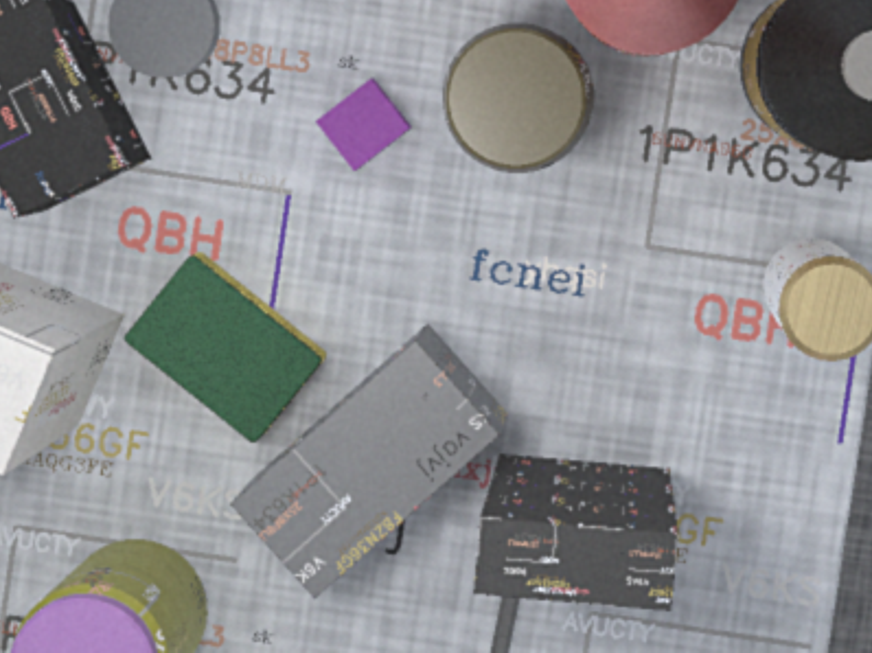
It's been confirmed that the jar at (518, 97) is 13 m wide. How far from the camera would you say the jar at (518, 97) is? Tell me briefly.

Maybe 1.21 m.

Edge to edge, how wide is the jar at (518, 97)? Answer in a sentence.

That 13 m doesn't fit this picture. I'd estimate 0.08 m.

